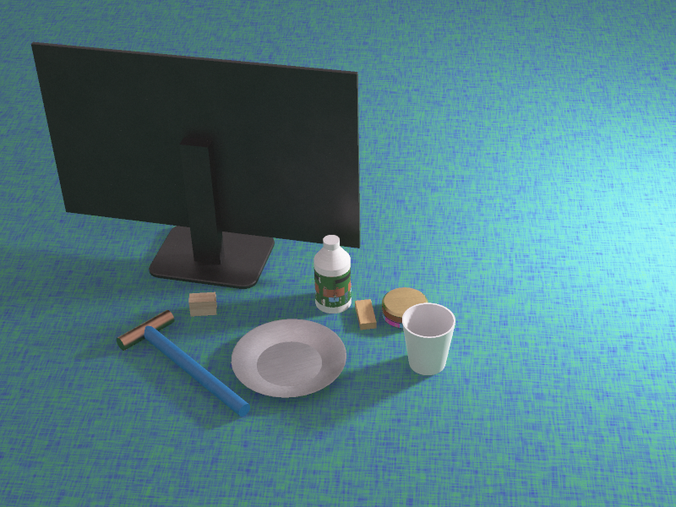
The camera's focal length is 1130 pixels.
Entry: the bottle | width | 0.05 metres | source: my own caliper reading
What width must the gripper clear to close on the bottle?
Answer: 0.05 metres wide.
